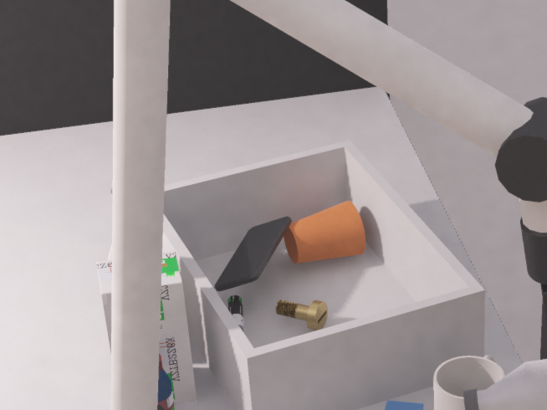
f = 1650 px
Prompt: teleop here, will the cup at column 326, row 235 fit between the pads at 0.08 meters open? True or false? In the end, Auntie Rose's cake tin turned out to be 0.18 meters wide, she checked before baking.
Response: True

